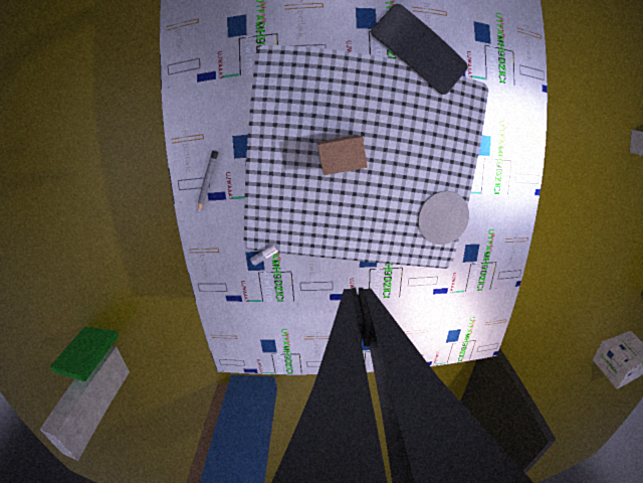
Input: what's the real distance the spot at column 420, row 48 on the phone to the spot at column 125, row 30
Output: ~1212 millimetres
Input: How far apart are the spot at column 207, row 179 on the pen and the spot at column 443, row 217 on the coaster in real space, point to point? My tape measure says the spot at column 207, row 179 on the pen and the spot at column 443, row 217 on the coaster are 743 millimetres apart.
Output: 743 millimetres
